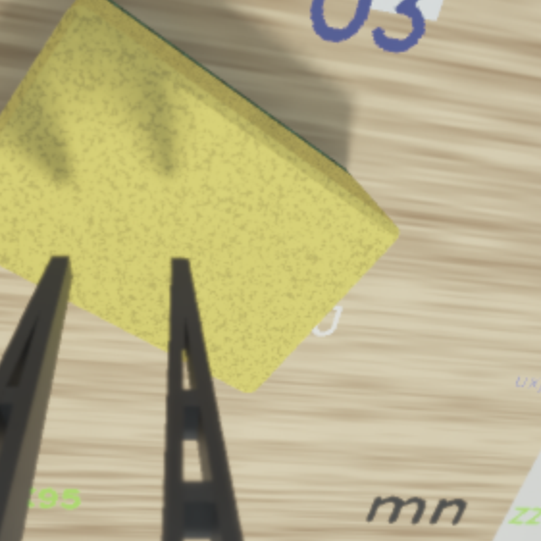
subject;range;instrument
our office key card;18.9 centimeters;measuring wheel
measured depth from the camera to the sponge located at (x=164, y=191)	12.1 centimeters.
